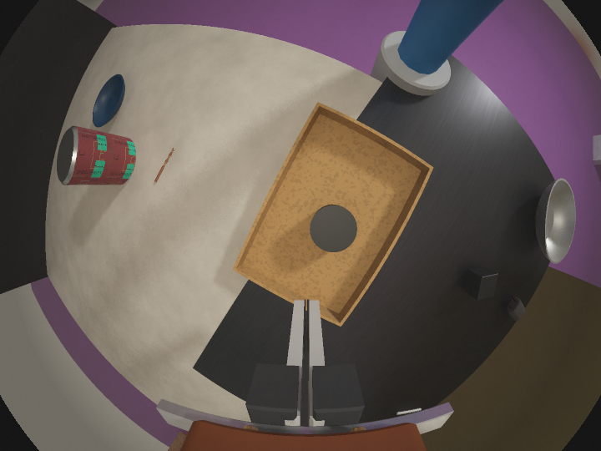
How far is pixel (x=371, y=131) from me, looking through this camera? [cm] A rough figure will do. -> Looks like 18cm.
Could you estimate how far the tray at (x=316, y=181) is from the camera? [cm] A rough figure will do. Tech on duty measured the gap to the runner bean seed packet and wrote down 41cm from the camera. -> The camera is 21cm from the tray at (x=316, y=181).
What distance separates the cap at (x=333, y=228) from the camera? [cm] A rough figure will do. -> Estimated at 19cm.
